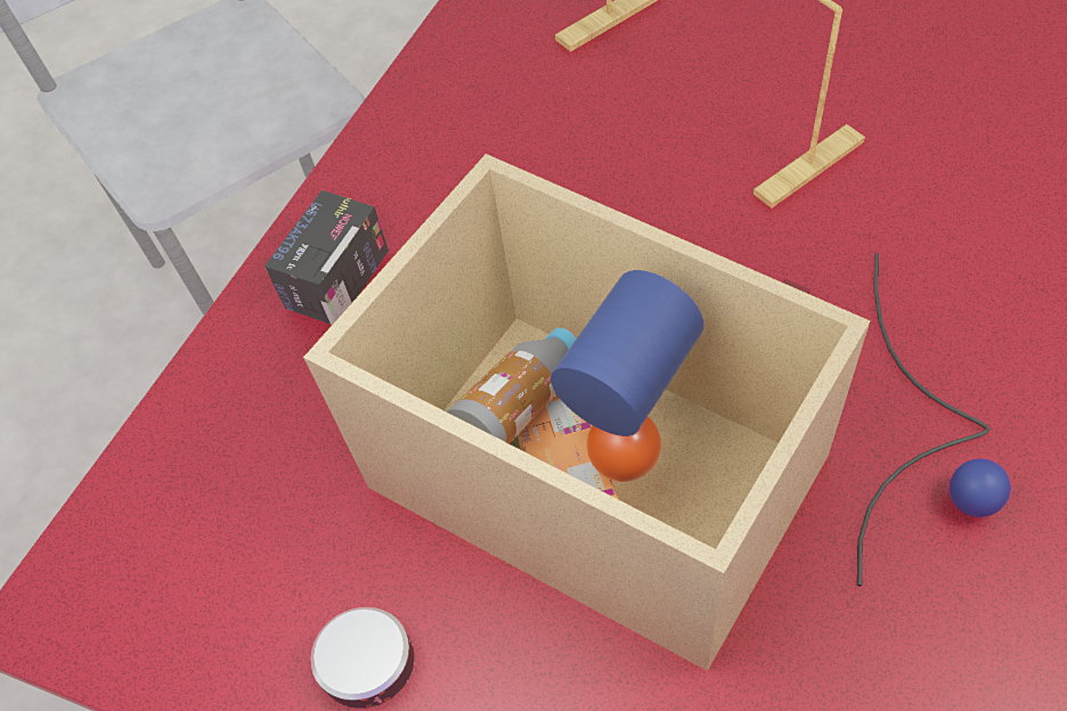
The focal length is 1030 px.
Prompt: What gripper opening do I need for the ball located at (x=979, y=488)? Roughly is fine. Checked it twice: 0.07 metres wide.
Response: 0.07 metres

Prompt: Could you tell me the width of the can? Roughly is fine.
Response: 0.11 metres

